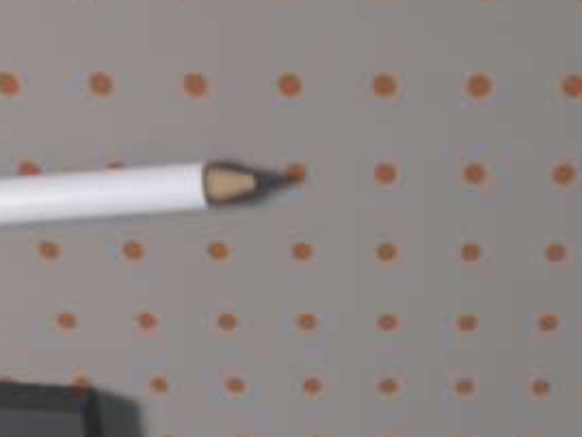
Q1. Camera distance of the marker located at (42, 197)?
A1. 28.4 centimeters

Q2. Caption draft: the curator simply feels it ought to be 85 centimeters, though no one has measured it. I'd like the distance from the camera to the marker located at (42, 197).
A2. 28.4 centimeters

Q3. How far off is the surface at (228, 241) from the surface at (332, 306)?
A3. 4.6 centimeters

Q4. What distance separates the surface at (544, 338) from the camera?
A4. 30 centimeters

